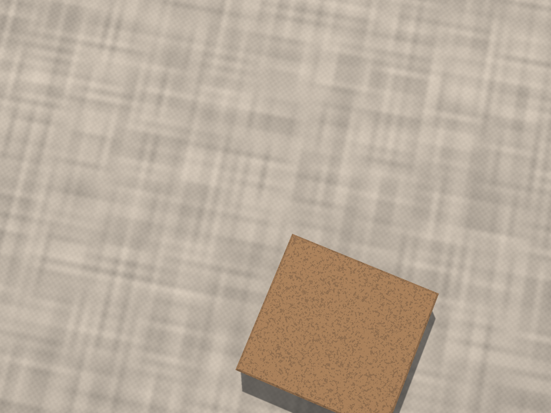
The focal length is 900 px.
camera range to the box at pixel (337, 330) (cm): 34.9
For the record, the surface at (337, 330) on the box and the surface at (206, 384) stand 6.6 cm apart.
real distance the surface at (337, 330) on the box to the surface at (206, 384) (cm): 6.6
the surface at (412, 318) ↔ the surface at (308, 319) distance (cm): 4.1
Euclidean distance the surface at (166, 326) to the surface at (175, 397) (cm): 3
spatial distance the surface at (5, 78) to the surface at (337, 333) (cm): 18.8
